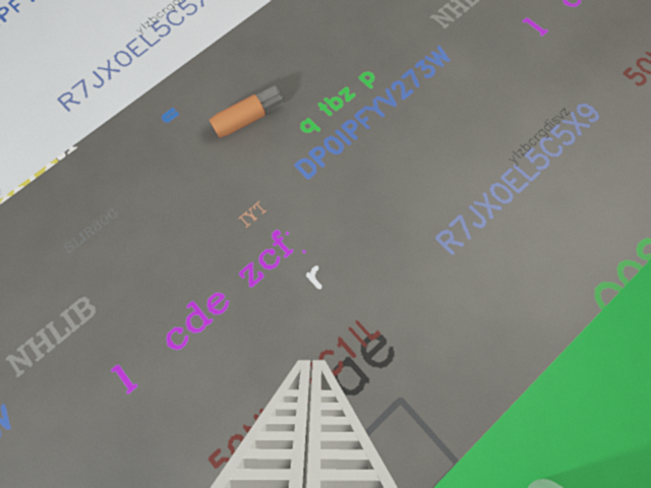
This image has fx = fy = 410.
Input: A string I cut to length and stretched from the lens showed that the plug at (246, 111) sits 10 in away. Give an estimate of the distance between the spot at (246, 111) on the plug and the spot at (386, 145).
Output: Roughly 3.6 in
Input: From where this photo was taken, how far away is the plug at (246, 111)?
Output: 10 in
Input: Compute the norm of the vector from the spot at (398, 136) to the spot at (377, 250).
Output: Roughly 3 in
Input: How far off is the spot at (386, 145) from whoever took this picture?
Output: Roughly 10.2 in
